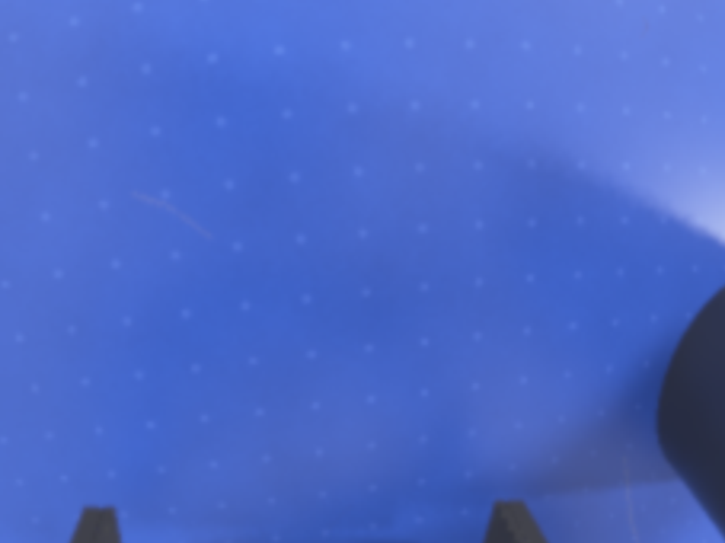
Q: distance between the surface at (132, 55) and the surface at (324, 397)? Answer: The Euclidean distance from the surface at (132, 55) to the surface at (324, 397) measures 0.059 meters.
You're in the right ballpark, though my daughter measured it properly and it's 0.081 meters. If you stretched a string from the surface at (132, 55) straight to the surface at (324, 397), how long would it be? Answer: Taking depth into account, the surface at (132, 55) and the surface at (324, 397) are 0.081 meters apart.
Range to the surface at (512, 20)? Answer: Measured from the camera, the surface at (512, 20) is 0.11 meters away.
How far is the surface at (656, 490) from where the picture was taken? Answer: The surface at (656, 490) has a depth from the camera of 0.153 meters.
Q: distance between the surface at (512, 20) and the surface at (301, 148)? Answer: The distance from the surface at (512, 20) to the surface at (301, 148) is 0.051 meters.
